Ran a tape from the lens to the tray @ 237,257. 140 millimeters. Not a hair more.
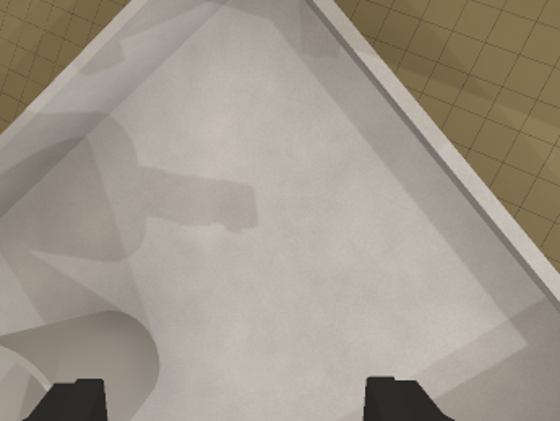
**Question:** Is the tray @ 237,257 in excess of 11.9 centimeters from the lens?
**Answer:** Yes

